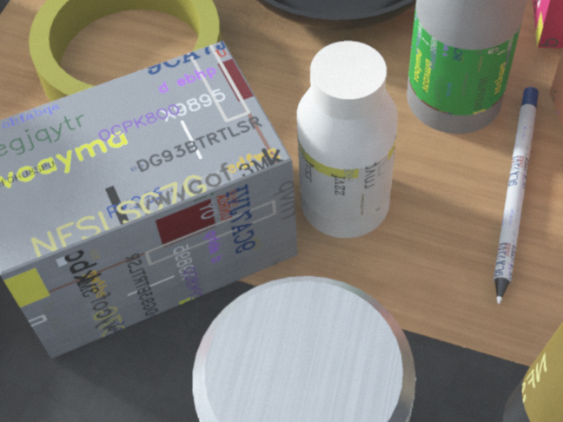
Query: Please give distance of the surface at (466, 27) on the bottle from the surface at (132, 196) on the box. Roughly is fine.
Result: 16 cm
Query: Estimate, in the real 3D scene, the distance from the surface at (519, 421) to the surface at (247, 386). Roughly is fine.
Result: 8 cm
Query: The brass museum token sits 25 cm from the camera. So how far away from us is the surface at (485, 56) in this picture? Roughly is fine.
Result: 42 cm
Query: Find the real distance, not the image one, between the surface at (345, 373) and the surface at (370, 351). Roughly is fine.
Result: 1 cm
